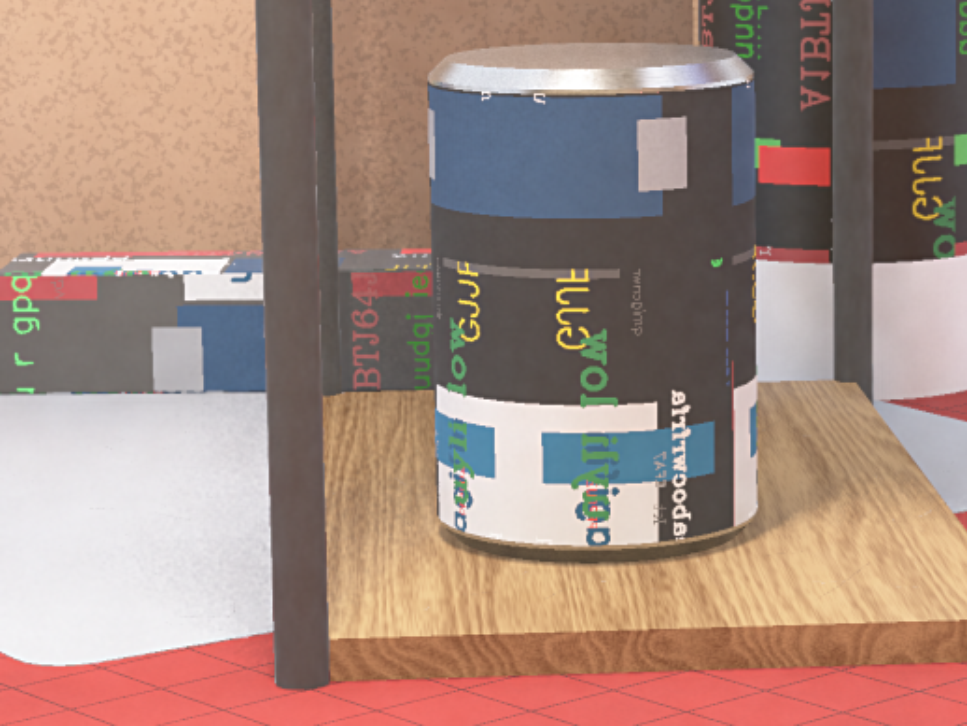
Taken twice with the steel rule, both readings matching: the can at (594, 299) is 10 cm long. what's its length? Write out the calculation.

Real size ≈ 10.0 cm (given)
There's nothing to calculate: the length is 10.0 cm.
